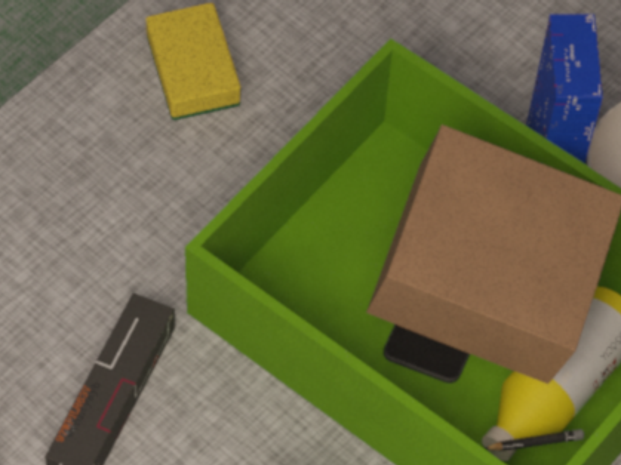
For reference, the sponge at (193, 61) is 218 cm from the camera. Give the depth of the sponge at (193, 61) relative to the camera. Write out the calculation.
Depth ≈ 218.0 cm (your figure)
So the depth is 218.0 cm.
